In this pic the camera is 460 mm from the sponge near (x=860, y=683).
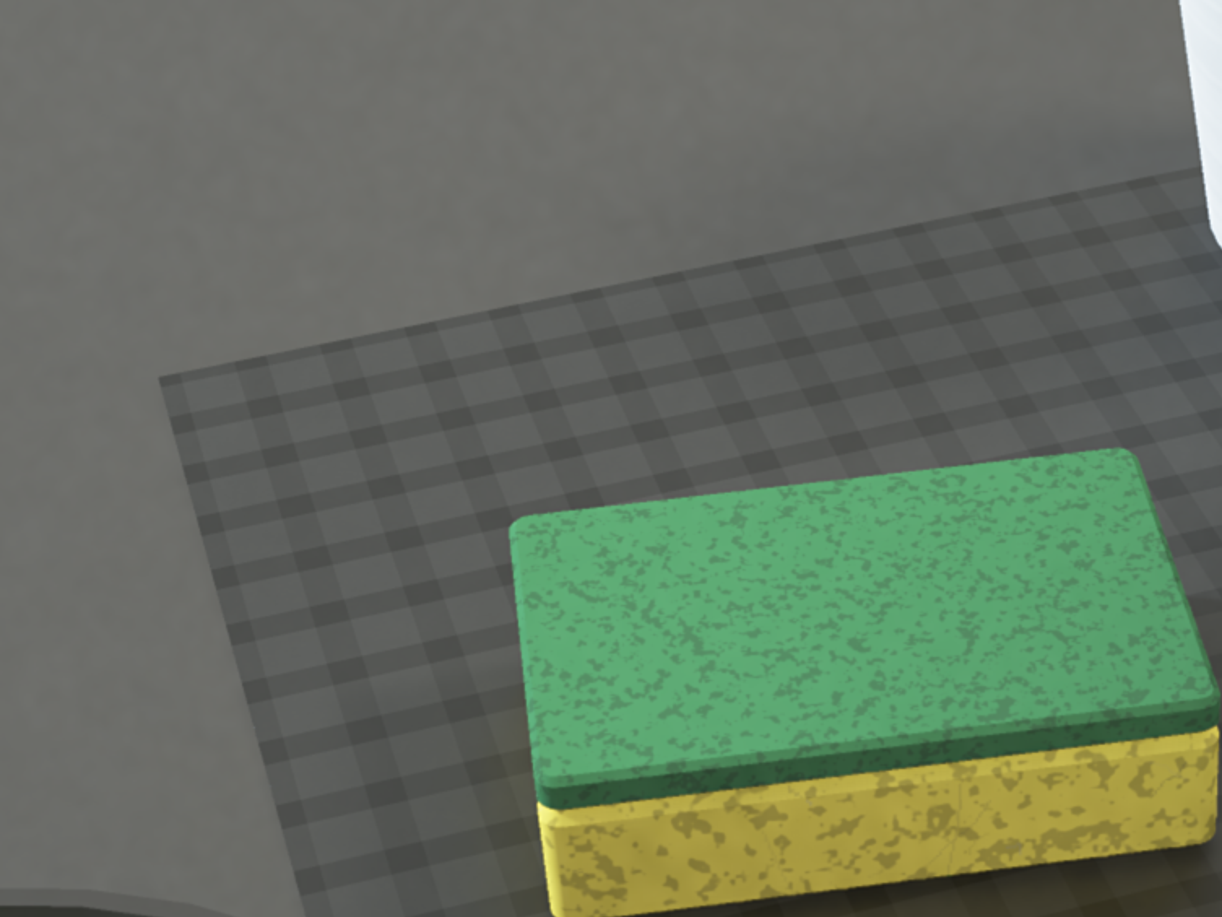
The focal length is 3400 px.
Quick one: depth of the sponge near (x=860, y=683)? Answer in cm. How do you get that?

Depth = 46.0 cm (as stated)
There's nothing to calculate: the depth is 46.0 cm.
